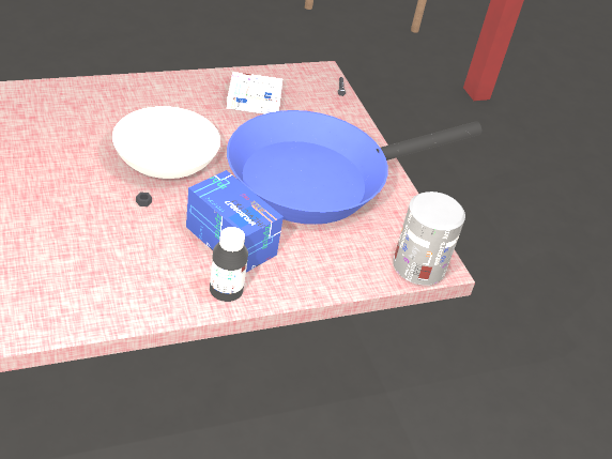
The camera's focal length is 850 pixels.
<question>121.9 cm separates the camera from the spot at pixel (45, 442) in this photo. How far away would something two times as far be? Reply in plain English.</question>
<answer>Going by the figure you gave, it's 243.8 cm.</answer>
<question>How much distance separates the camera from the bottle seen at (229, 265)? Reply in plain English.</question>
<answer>The depth is 79.5 cm.</answer>
